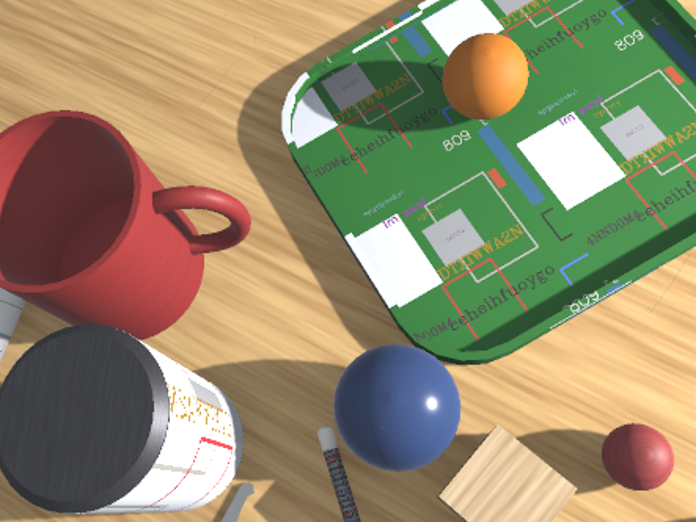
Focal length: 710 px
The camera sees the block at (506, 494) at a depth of 296 mm.
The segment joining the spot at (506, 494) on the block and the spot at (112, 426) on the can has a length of 162 mm.
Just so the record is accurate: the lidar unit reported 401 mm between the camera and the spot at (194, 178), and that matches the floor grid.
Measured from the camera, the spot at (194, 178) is 401 mm away.
